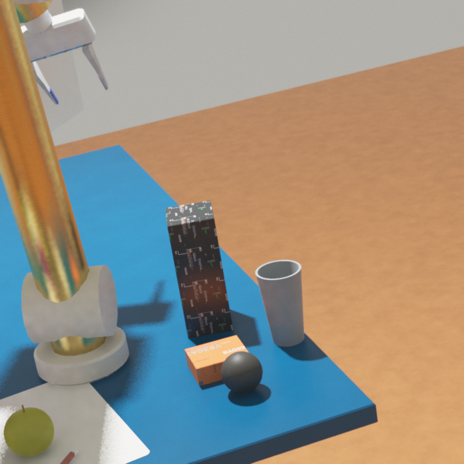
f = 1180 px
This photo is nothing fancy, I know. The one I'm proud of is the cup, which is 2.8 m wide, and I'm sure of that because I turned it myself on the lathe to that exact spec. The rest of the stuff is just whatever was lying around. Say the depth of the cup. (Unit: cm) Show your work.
2.8 m can't be right, so I'll go by the picture.
Physical size ≈ 5.5 cm
Endpoints: (263, 304), (302, 302)
Apparent size = √((302 − 263)² + (304 − 302)²) = 39 px
Distance from the camera = focal length × physical size ÷ apparent size = 1180 × 5.5 ÷ 39 = 166.4 cm
